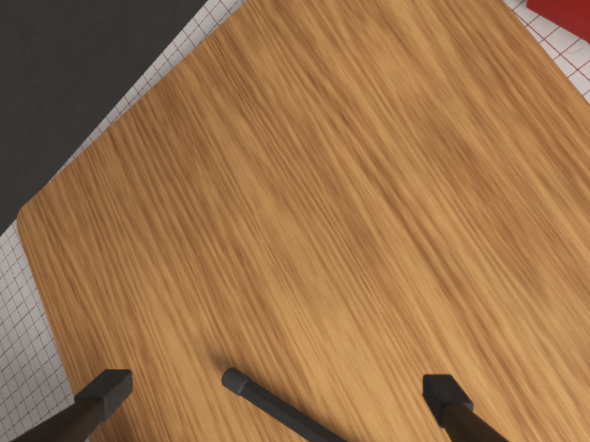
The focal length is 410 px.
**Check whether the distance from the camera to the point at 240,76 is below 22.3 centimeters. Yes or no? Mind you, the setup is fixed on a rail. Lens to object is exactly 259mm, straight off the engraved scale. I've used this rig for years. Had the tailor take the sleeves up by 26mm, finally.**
no

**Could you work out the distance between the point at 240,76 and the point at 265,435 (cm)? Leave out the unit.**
21.5

